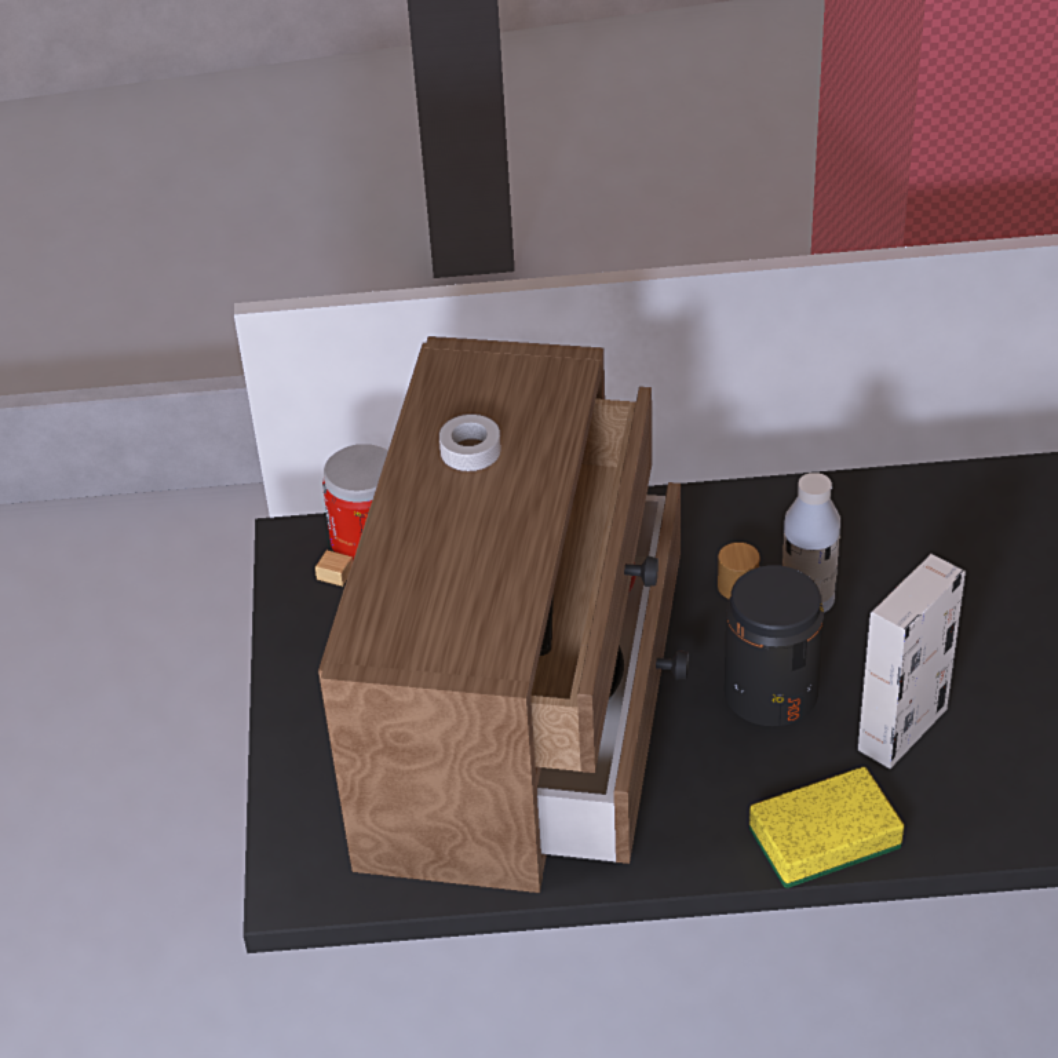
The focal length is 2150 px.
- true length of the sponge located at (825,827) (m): 0.12
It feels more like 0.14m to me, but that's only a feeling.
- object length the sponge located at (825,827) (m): 0.12
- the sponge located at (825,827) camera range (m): 1.85
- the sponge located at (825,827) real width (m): 0.08
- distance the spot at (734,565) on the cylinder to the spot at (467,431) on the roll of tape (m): 0.33
